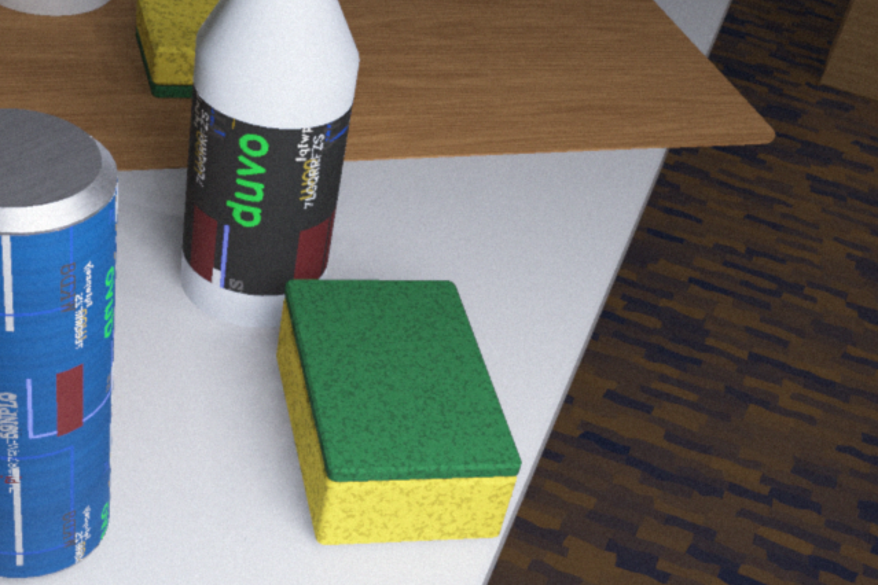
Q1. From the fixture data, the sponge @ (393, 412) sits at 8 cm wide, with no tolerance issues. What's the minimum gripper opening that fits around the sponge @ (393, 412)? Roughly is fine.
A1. 8 cm

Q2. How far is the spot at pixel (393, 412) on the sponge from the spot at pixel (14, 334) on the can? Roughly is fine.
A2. 15 cm

